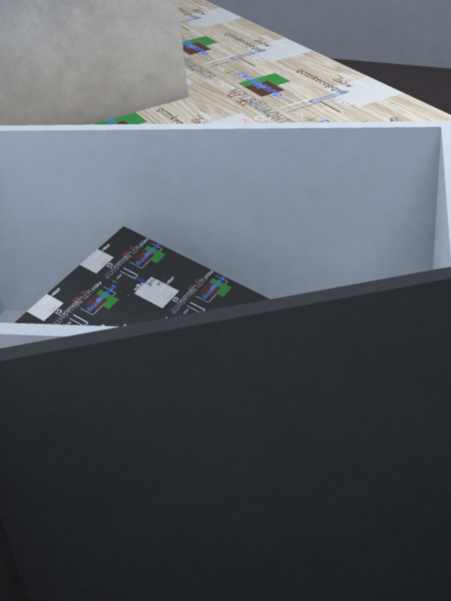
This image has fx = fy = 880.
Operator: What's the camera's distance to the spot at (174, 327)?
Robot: 34.9 cm
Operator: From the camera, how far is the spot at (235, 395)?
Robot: 37.3 cm
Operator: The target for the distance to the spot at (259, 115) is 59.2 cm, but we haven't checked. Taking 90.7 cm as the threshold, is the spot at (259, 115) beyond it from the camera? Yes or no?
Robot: Yes
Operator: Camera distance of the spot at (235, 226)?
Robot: 68 cm
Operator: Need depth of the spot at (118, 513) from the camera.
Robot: 39.8 cm
